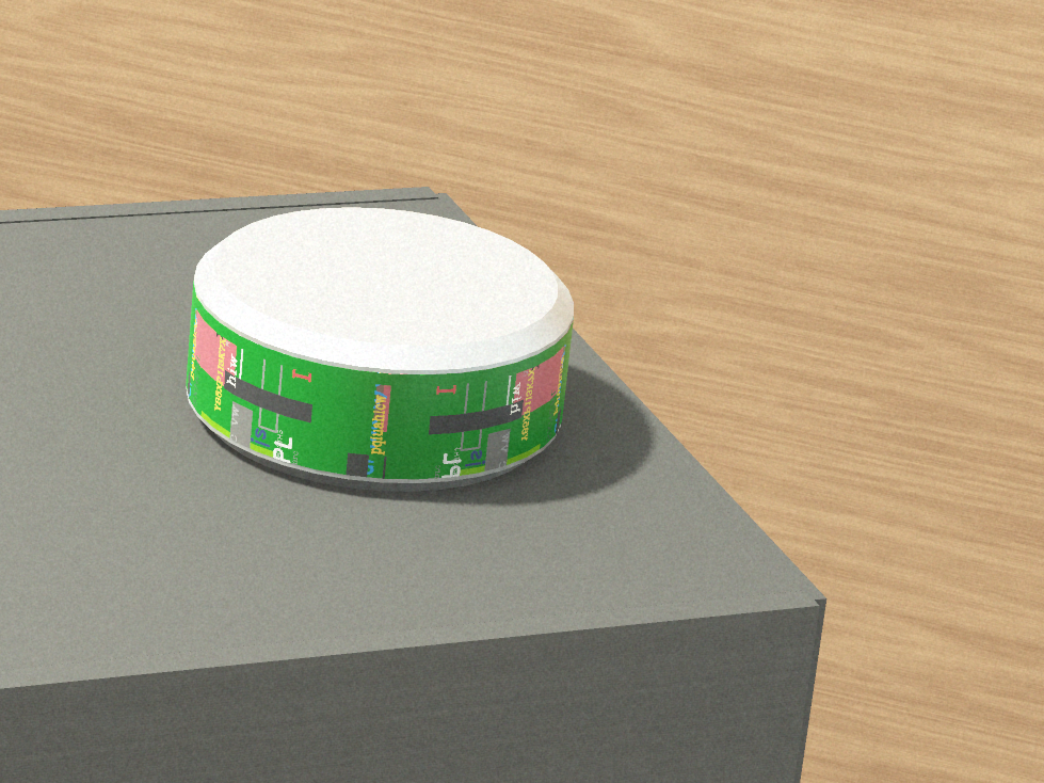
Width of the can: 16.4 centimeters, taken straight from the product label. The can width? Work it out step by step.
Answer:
True span = 16.4 cm (from the question)
There's nothing to calculate: the width is 16.4 cm.
